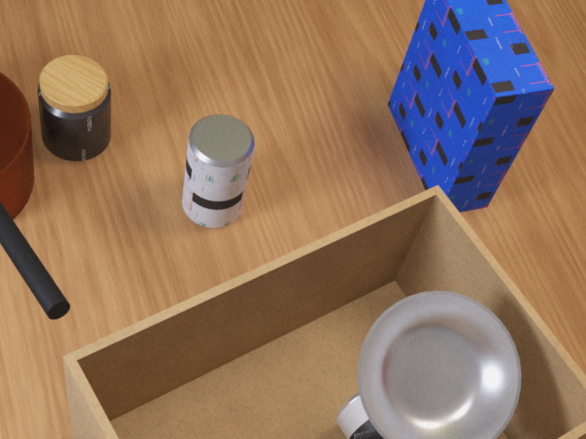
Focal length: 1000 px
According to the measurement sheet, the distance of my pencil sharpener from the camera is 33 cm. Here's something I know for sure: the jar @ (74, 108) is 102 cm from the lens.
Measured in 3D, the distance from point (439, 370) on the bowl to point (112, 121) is 48 cm.
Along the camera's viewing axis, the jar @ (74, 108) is 102 cm out.
